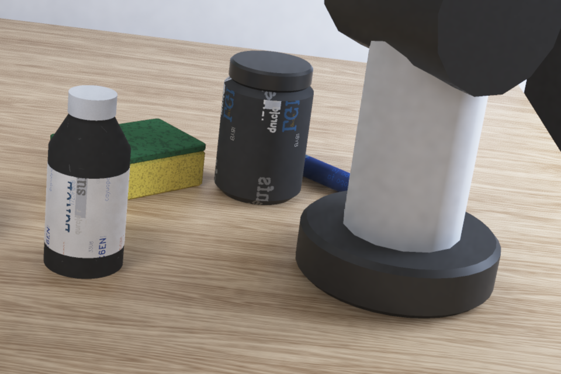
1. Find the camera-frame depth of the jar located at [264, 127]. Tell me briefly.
Around 82 centimeters.
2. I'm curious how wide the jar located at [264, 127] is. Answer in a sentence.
It measures about 6.8 centimeters.
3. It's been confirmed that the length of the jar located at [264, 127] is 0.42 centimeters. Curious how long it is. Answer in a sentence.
0.42 centimeters can't be right. It looks like about 11.9 centimeters.
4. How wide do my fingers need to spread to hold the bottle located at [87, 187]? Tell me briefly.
Roughly 5 centimeters.
